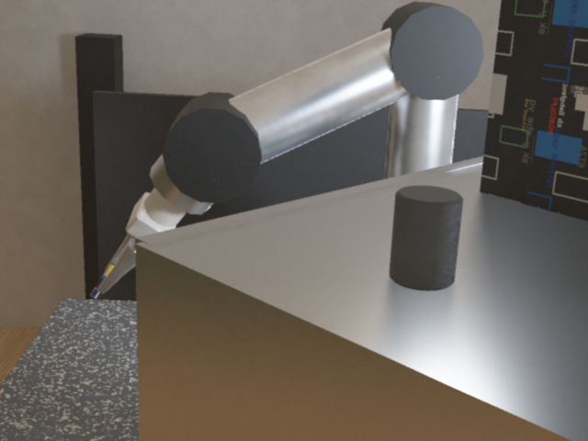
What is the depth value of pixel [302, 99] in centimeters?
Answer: 85.9 centimeters
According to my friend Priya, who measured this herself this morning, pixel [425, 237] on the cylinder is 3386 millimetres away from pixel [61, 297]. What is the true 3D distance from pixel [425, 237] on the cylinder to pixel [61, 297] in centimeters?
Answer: 338.6 centimeters
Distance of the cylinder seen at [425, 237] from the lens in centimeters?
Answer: 32.2 centimeters
